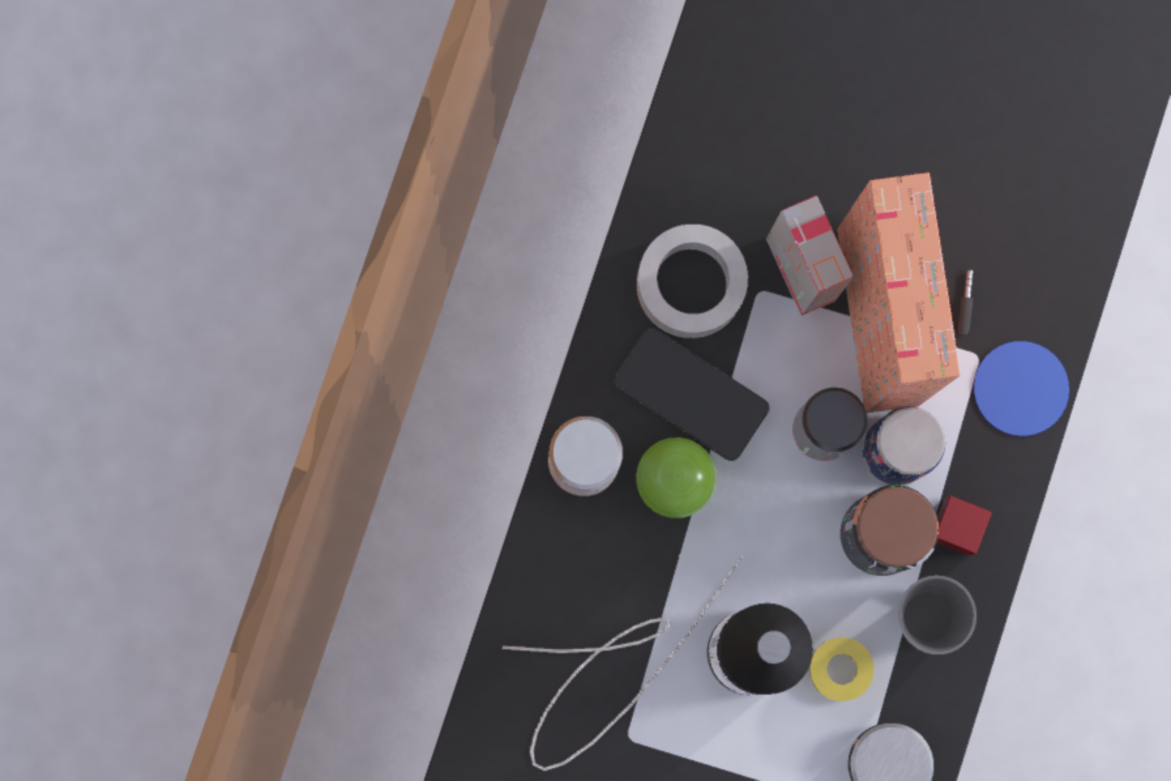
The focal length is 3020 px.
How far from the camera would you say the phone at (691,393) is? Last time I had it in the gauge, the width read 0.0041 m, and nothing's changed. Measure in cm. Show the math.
0.0041 m can't be right, so I'll go by the picture.
Physical size ≈ 7.4 cm
Opposite edges: (671, 424), (710, 365)
Size in pixels = √((710 − 671)² + (424 − 365)²) = 71 px
Depth = focal length × physical size / size in pixels = 3020 × 7.4 / 71 = 314.8 cm
